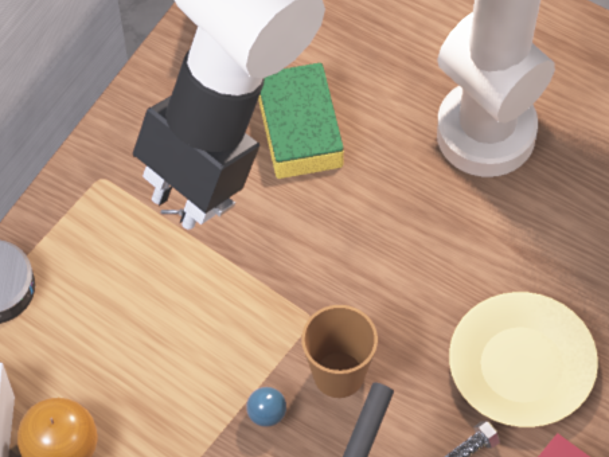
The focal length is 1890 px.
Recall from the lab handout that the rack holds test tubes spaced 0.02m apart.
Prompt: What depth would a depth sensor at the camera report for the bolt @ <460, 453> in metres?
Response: It's about 1.84m away.

